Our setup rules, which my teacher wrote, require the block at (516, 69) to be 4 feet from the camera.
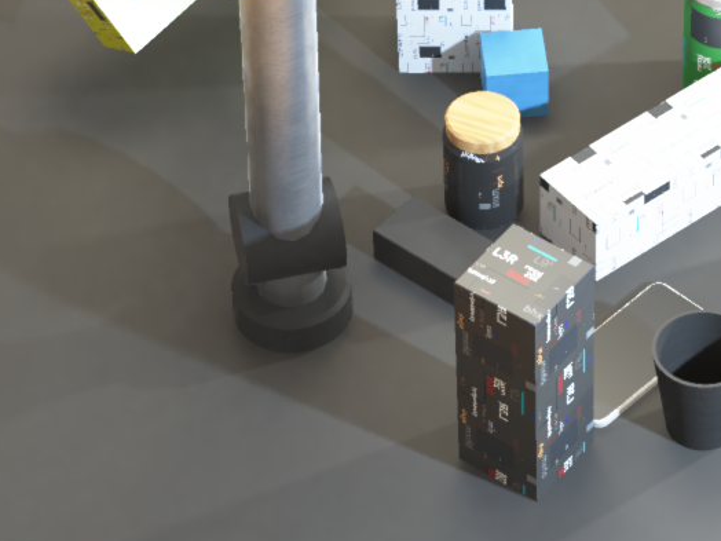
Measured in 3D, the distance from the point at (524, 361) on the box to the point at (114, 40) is 2 feet.
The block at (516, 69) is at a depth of 11 feet.
